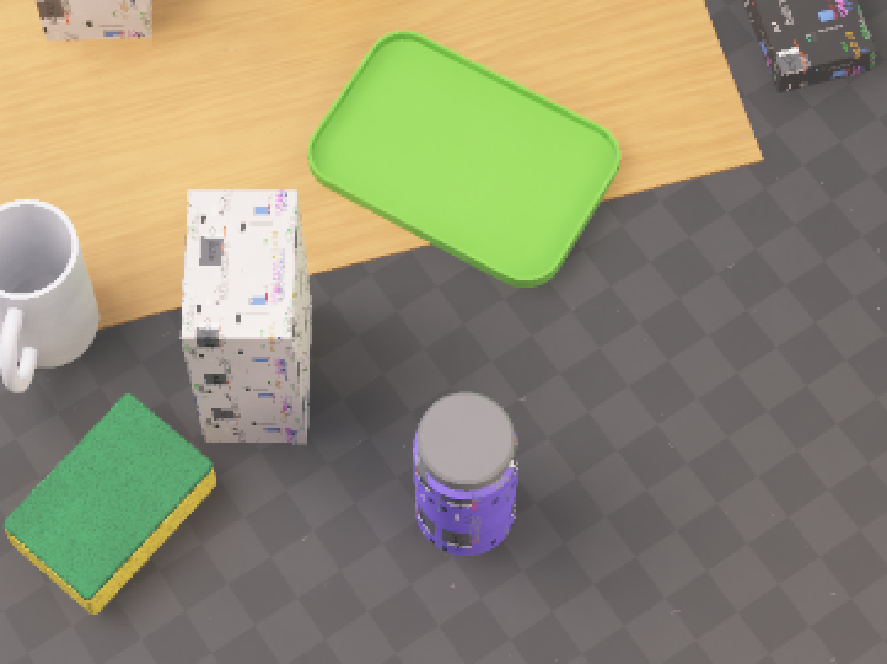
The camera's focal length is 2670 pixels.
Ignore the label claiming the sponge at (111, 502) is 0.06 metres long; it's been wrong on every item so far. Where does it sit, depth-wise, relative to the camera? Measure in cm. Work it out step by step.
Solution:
Physical size ≈ 11.4 cm
Edges: (46, 572), (176, 431)
Size in pixels = √((176 − 46)² + (572 − 431)²) = 192 px
Depth = focal length × physical size / size in pixels = 2670 × 11.4 / 192 = 158.5 cm
